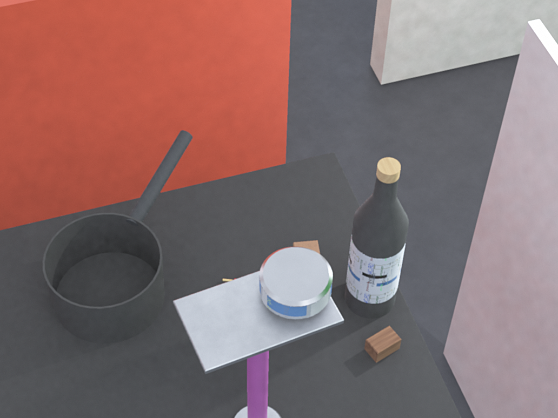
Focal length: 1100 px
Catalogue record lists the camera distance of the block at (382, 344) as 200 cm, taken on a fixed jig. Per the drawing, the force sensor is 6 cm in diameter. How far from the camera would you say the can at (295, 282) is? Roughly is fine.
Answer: 161 cm
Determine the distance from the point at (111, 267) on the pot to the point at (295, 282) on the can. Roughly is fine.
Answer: 63 cm
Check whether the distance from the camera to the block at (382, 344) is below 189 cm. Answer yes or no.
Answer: no
